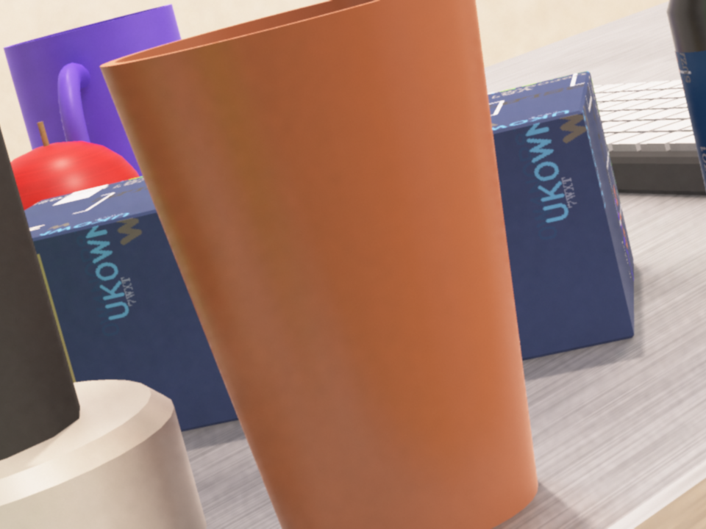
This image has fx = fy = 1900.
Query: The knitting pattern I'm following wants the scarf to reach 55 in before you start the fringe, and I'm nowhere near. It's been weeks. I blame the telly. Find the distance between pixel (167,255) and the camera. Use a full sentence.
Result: Pixel (167,255) sits 19.9 in from the camera.
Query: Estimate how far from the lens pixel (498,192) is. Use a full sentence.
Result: The scene depth at pixel (498,192) is 14.8 in.
